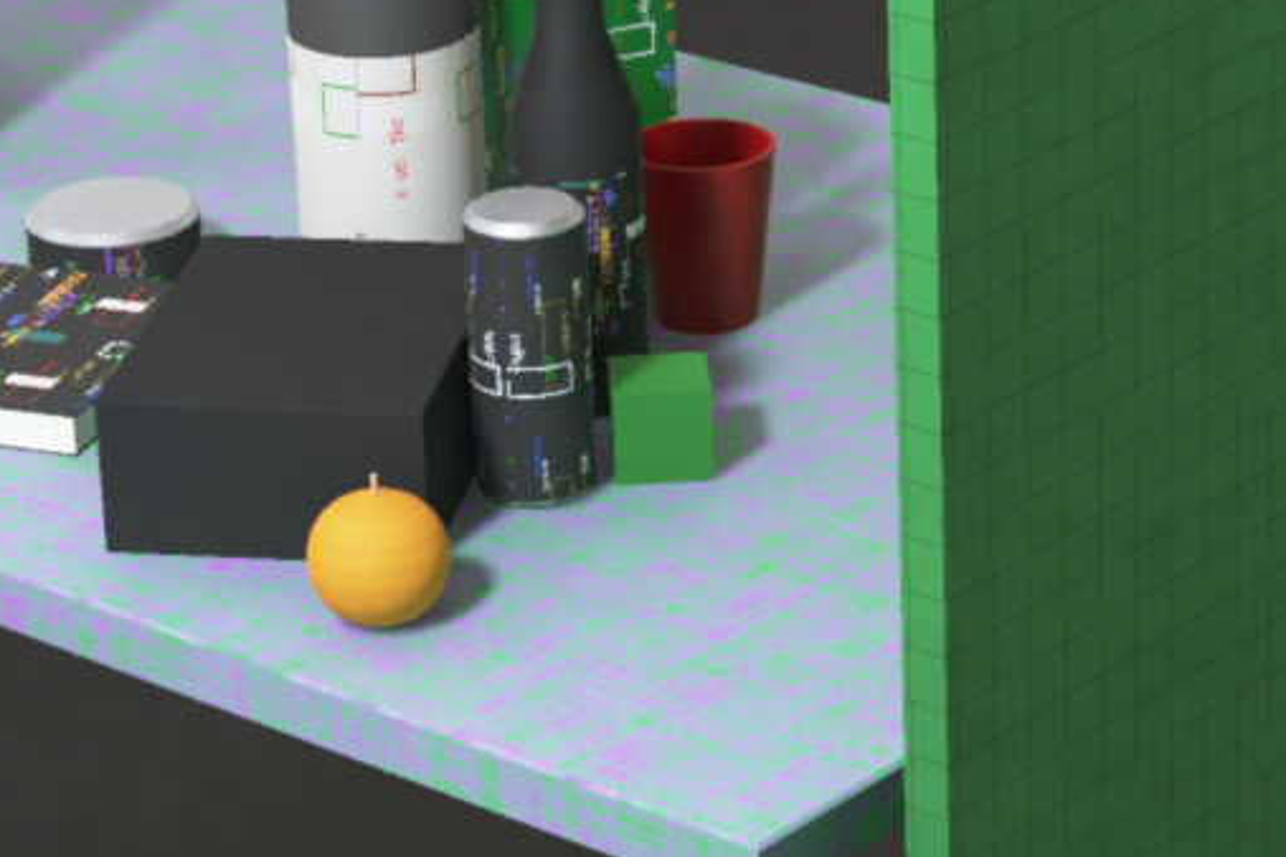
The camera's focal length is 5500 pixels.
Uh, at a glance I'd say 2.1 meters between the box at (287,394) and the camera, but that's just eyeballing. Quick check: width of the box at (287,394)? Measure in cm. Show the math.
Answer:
Depth ≈ 237.8 cm
Edge pixels: (103, 392), (470, 404)
Span in pixels = √((470 - 103)² + (404 - 392)²) = 367 px
Physical span = depth × span in pixels / focal length = 237.8 × 367 / 5500 = 15.9 cm
